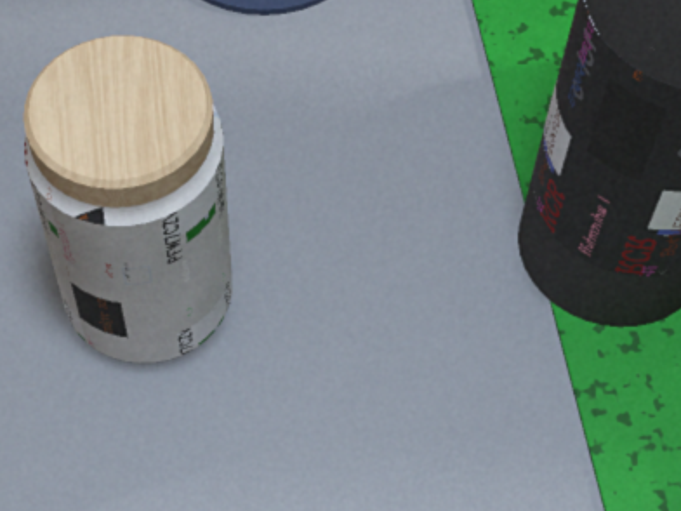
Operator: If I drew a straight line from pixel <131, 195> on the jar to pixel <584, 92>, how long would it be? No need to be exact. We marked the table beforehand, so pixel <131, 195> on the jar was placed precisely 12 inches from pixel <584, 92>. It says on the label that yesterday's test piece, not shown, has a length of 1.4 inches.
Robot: 12 inches
